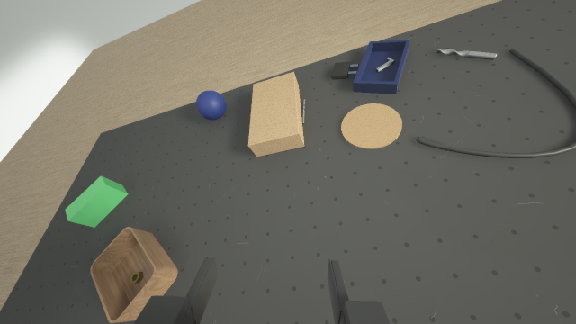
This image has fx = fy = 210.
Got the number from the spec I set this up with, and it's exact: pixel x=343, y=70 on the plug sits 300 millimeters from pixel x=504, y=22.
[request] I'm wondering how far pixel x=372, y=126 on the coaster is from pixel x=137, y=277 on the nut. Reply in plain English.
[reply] A straight line from pixel x=137, y=277 on the nut to pixel x=372, y=126 on the coaster would be 467 millimeters long.
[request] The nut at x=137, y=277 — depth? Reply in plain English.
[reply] The camera is separated from the nut at x=137, y=277 by 344 millimeters.
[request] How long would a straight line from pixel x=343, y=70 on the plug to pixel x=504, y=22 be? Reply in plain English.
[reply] The segment joining pixel x=343, y=70 on the plug and pixel x=504, y=22 has a length of 300 millimeters.
